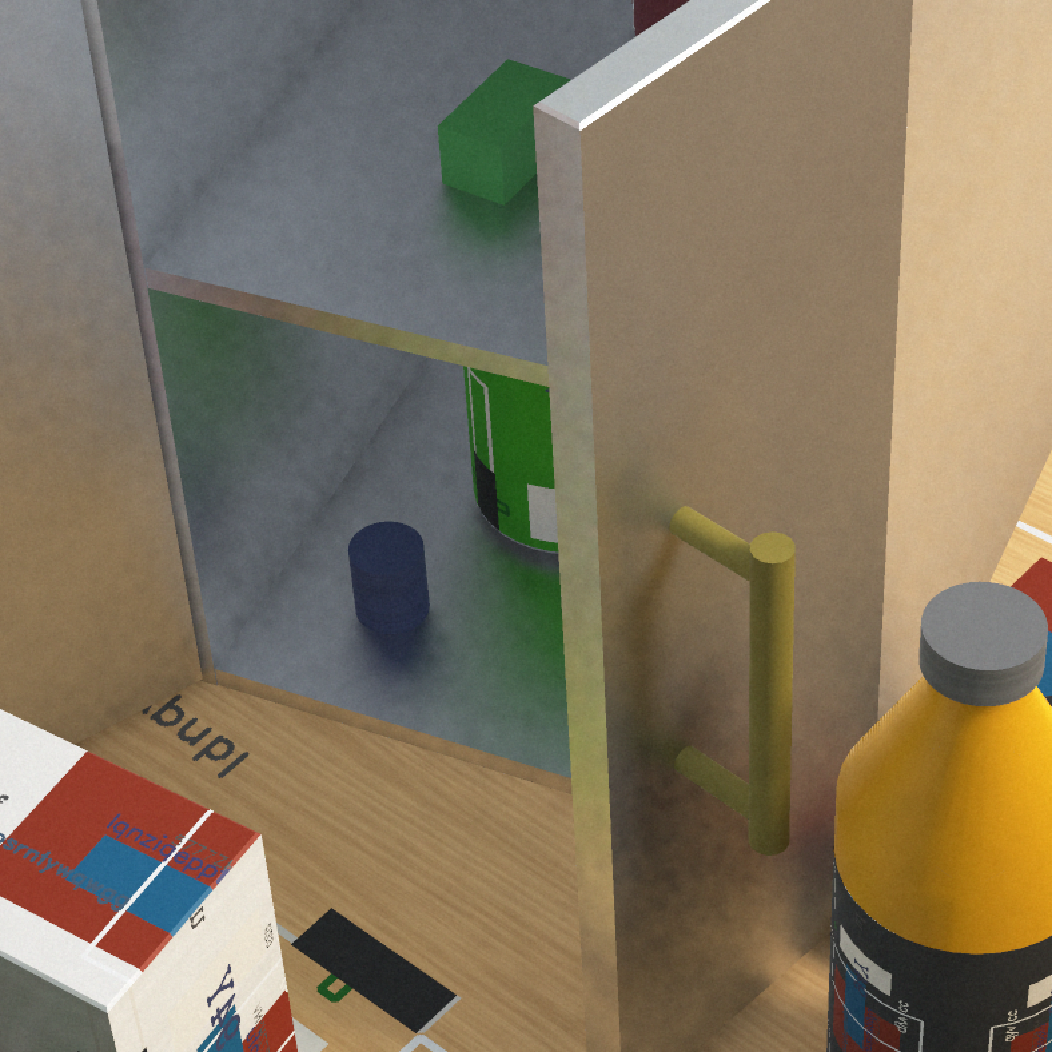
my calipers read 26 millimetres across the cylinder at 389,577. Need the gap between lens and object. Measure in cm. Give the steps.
Actual size ≈ 2.6 cm (your figure)
Endpoints: (352, 581), (427, 574)
Apparent size = √((427 - 352)² + (581 - 574)²) = 75 px
Focal length ≈ 3000 px
Distance from the camera = focal length · actual size / apparent size = 3000 · 2.6 / 75 = 104.0 cm
